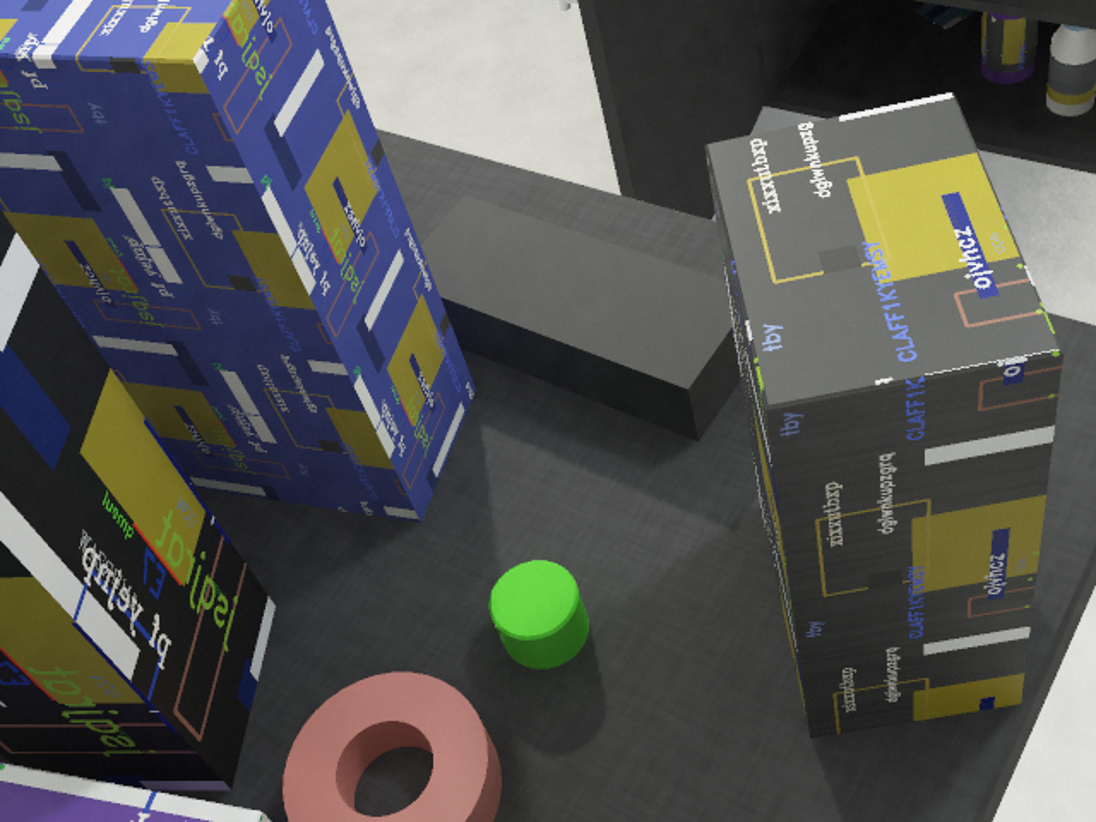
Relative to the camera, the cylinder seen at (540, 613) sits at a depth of 46.1 cm.
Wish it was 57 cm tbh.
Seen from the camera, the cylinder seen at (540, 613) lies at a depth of 46.1 cm.
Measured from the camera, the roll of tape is 45.6 cm away.
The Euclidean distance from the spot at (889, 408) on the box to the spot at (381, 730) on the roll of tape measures 21.9 cm.
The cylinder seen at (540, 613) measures 2.9 cm across.
